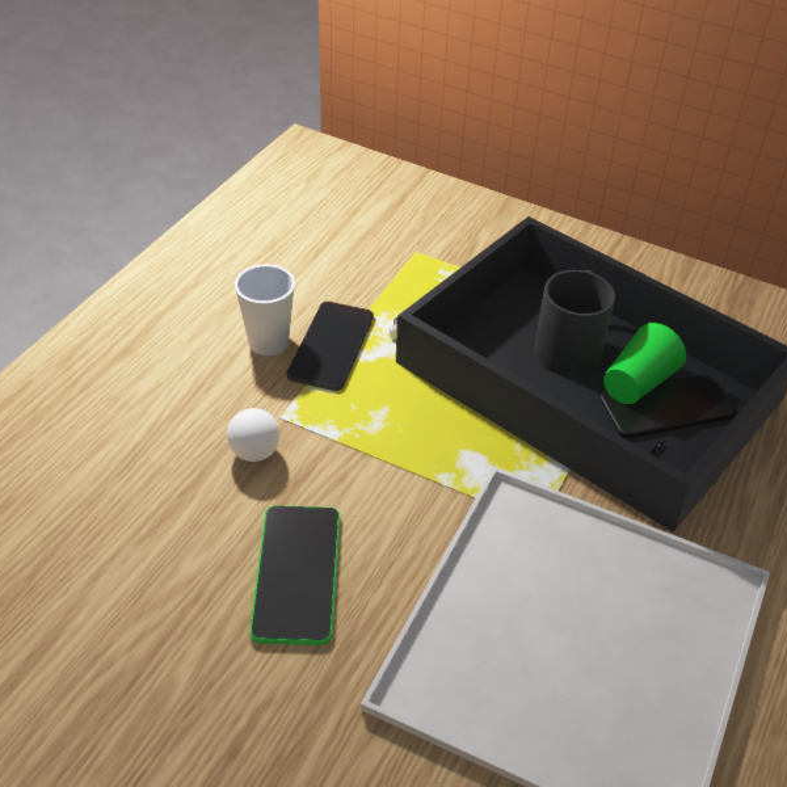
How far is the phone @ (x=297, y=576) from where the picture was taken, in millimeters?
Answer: 1048
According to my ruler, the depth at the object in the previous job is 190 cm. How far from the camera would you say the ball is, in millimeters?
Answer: 1120
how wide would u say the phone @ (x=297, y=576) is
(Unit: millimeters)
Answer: 76
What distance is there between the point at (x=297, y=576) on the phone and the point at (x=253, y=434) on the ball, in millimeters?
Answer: 163
